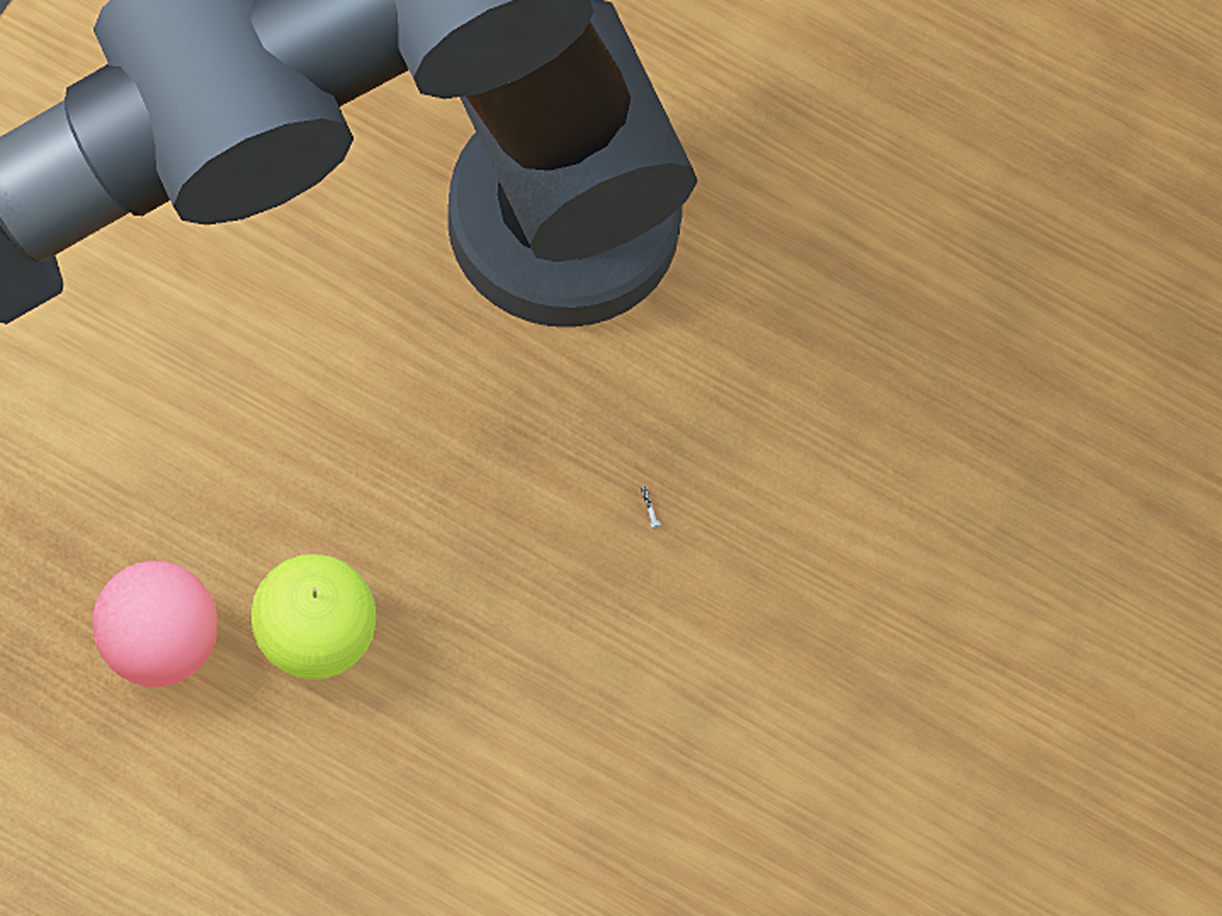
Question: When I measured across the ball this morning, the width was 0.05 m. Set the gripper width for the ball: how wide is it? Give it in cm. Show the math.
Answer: Physical size = 5.0 cm (from the question)
There's nothing to calculate: the width is 5.0 cm.
